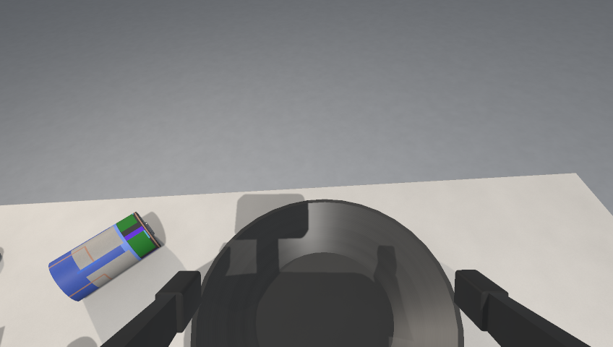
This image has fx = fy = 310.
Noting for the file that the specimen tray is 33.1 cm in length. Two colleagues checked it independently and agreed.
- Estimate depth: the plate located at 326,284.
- about 21.4 cm
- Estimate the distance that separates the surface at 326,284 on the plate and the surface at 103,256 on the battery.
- about 15.3 cm
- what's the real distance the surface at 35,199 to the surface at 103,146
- about 38.1 cm
